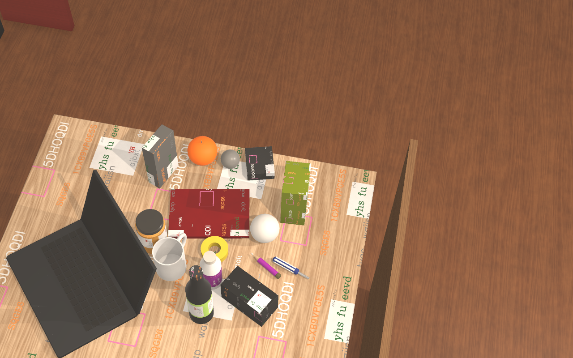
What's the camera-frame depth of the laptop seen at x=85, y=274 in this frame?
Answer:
2.13 m
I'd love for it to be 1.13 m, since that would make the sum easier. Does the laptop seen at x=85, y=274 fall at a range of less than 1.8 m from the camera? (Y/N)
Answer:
N
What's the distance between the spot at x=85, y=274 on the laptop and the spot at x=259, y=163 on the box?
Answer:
0.53 m
